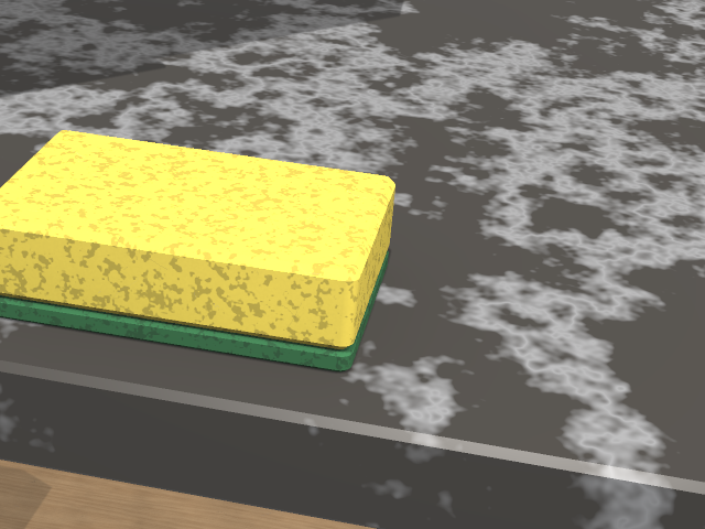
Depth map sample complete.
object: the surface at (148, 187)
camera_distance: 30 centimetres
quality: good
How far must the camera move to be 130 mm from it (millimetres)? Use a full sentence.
It works out to 170 mm.
